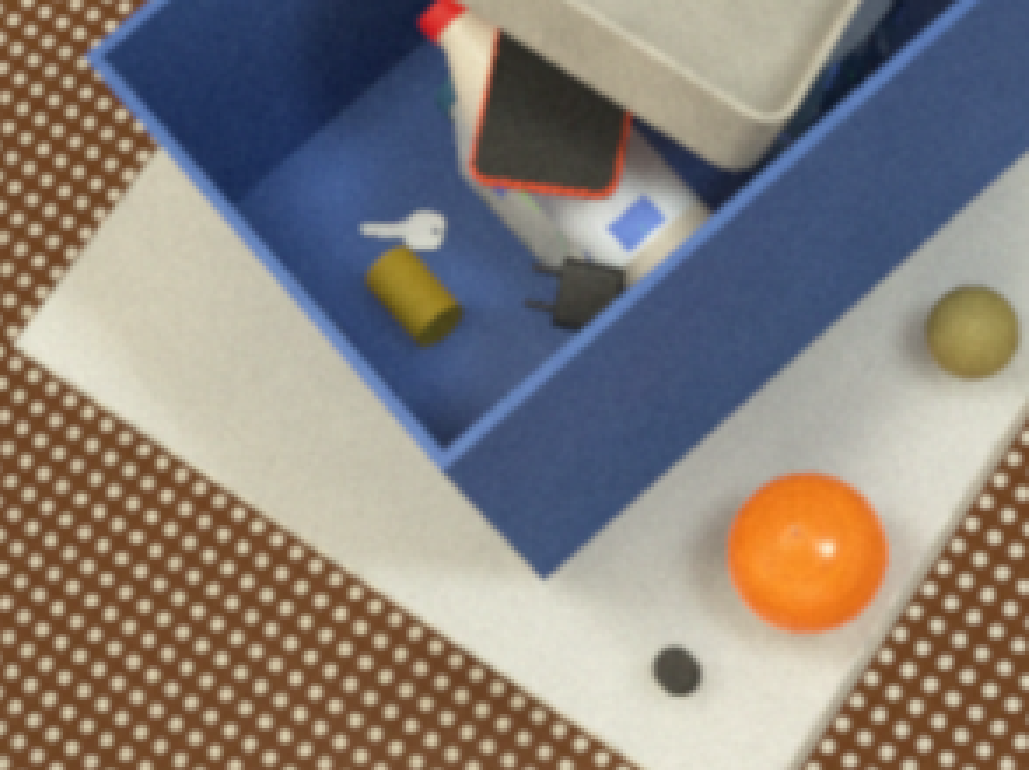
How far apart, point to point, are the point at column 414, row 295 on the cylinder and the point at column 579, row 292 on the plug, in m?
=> Approximately 0.14 metres
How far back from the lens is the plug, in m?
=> Approximately 1.6 metres
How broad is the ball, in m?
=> Approximately 0.05 metres
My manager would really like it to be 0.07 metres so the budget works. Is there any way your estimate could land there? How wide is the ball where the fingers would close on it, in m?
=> Approximately 0.05 metres
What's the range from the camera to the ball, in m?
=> Approximately 1.62 metres
